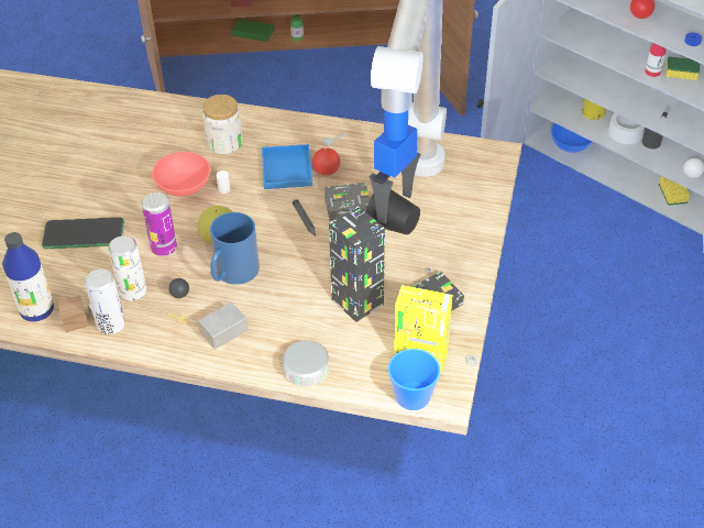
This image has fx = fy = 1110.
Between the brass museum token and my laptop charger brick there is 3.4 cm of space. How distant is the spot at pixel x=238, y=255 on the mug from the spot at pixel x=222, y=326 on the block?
15 cm.

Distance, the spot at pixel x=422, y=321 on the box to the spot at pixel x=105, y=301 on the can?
58 cm.

